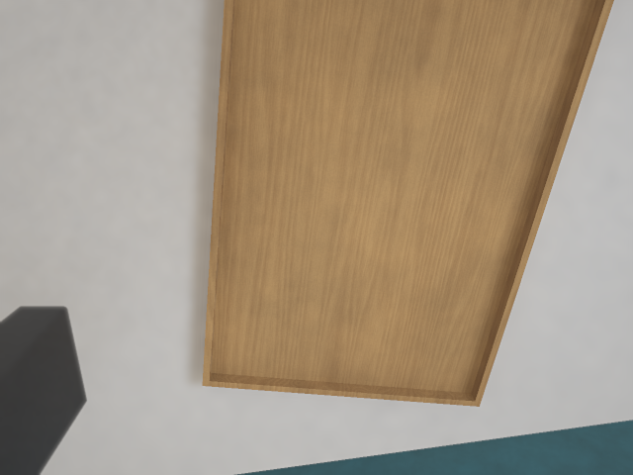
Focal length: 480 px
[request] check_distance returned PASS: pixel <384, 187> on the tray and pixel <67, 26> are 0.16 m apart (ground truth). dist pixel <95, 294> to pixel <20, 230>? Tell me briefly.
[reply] It comes to 0.049 m.
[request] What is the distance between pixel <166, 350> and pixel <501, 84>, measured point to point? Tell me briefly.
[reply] 0.225 m
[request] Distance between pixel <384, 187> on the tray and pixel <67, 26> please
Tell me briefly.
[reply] It's 0.16 m.
